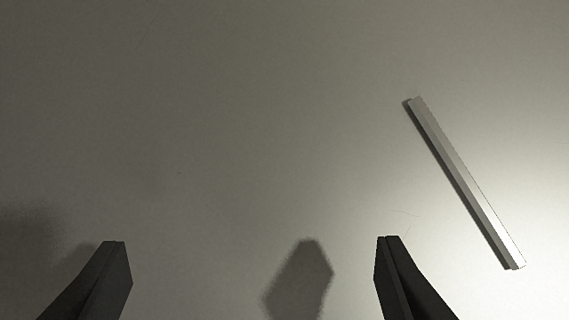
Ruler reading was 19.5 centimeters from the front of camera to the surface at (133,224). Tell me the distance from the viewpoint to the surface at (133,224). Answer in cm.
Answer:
19.5 centimeters
